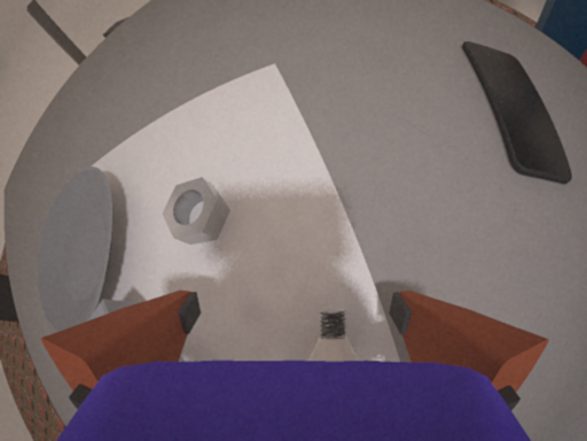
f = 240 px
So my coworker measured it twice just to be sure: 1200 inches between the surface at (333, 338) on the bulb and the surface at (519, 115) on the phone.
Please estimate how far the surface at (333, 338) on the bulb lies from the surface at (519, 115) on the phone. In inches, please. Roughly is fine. About 8 inches, going by the photo. Is 1200 inches a typo?
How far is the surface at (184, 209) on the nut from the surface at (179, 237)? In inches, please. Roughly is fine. 1 inch.
